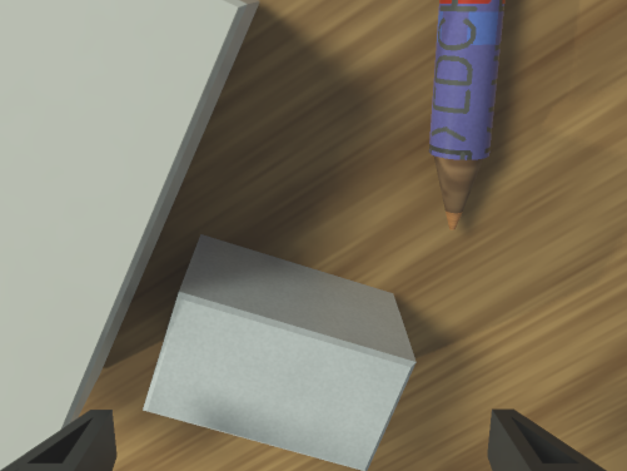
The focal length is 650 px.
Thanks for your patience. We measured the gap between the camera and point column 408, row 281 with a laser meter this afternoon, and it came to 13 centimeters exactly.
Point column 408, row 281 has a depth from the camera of 13 centimeters.
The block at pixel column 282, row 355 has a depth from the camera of 10 centimeters.
